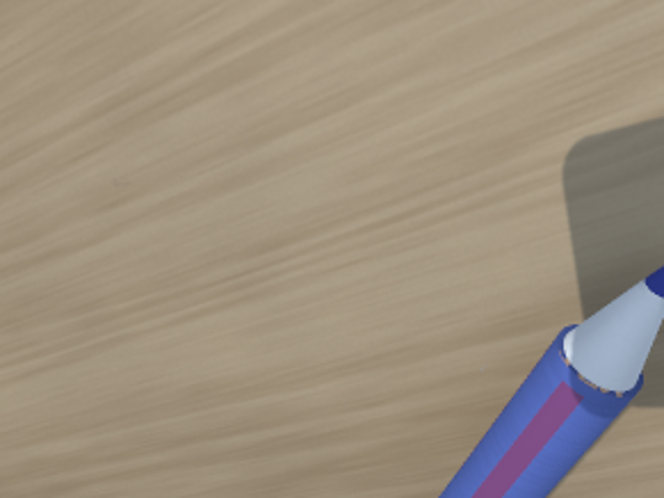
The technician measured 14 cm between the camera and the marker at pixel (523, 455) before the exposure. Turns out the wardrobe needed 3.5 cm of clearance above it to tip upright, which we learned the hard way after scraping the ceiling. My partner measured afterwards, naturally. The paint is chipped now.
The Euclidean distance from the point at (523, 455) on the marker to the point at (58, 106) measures 9.7 cm.
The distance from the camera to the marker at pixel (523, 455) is 14 cm.
